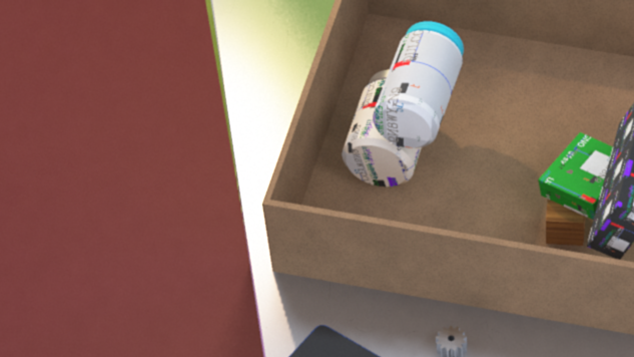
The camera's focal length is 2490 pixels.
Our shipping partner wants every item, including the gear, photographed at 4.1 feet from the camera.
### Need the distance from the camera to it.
8.8 feet

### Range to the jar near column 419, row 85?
8.9 feet

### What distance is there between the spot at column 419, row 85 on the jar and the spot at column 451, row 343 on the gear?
0.9 feet

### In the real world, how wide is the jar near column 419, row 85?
0.2 feet

